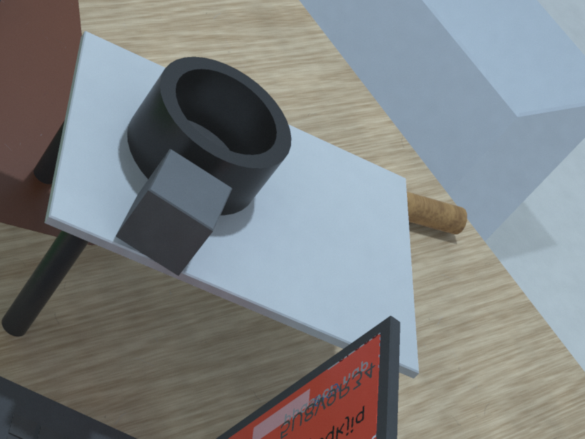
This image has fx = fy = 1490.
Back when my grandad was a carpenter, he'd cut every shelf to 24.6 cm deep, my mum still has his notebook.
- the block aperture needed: 5 cm.
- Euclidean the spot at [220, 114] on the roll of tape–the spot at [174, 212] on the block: 15.1 cm.
